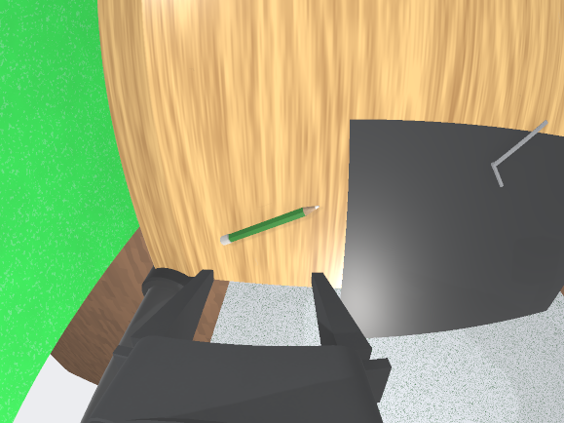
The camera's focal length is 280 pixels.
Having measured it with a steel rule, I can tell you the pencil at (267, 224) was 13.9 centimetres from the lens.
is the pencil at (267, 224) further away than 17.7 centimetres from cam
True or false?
false

